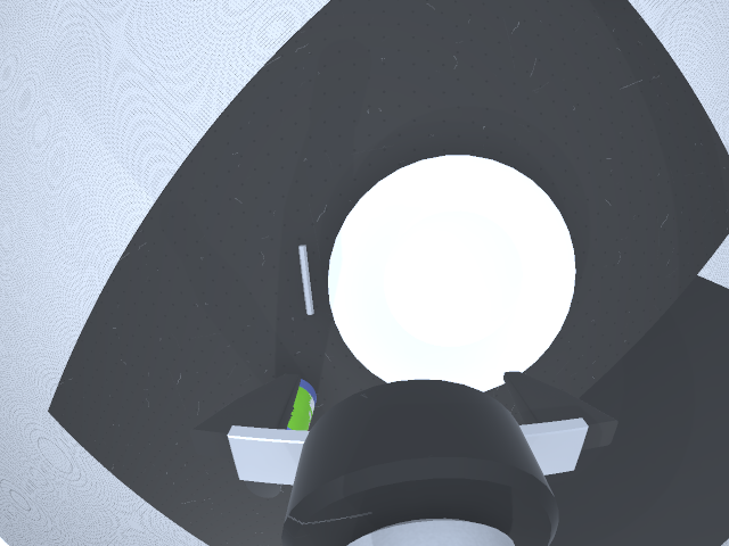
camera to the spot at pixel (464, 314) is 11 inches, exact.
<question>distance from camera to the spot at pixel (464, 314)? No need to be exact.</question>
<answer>11 inches</answer>
